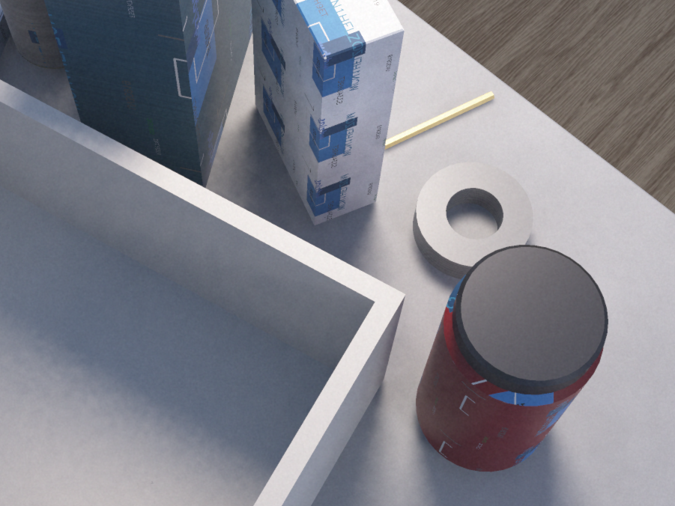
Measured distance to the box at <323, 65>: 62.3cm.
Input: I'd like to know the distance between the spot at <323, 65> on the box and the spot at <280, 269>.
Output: 11.7cm.
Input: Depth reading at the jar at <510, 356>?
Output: 58.7cm.
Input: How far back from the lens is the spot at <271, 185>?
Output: 81.2cm.
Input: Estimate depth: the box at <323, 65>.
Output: 62.3cm.
